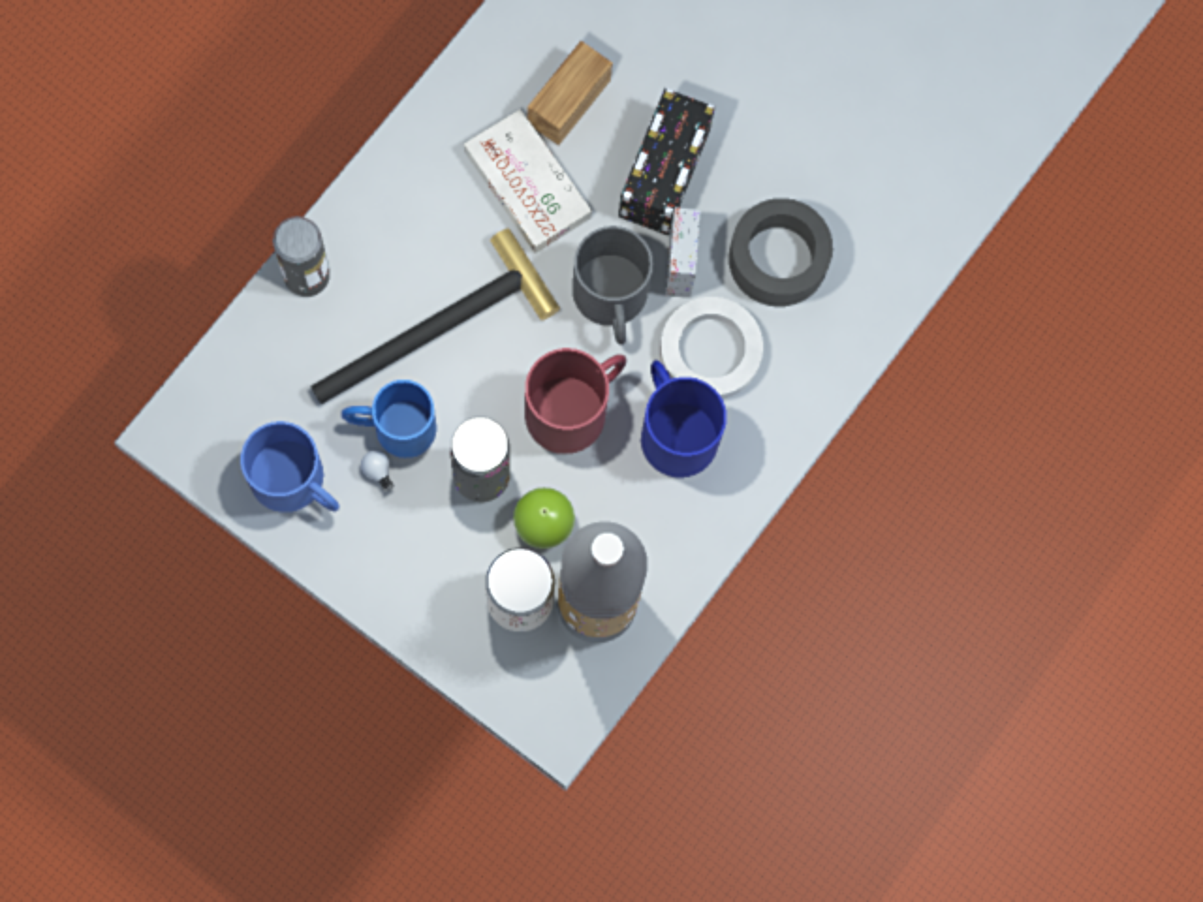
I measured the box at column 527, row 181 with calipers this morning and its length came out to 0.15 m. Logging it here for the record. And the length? 0.15 m
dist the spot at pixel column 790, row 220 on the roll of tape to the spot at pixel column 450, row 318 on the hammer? 0.4 m
